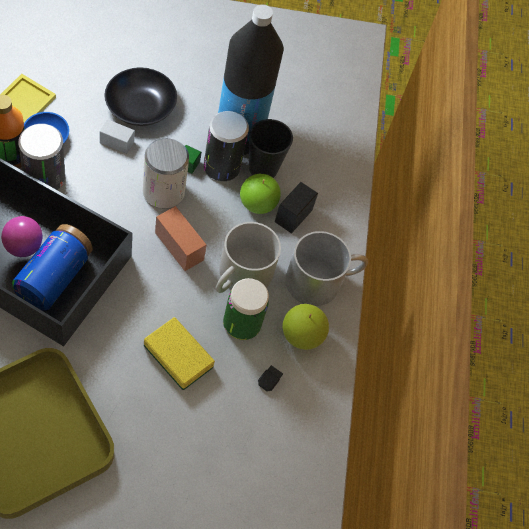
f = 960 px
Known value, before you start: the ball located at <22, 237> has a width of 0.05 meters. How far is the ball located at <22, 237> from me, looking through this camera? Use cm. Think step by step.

Physical span = 5.0 cm (given)
Opposite edges: (1, 236), (42, 236)
Span in the image = 42 - 1 = 41 px
Depth = focal length * physical span / span in the image = 960 * 5.0 / 41 = 117.1 cm
